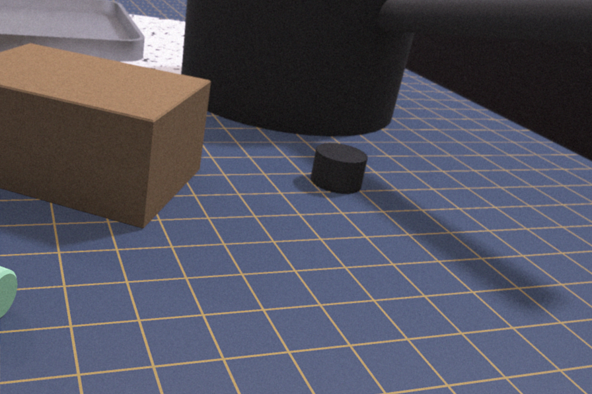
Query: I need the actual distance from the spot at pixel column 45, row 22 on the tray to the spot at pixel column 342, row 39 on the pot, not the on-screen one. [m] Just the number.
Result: 0.347
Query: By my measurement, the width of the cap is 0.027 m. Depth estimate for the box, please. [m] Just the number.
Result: 0.283
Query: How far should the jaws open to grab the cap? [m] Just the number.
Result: 0.027
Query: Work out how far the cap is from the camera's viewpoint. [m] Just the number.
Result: 0.343
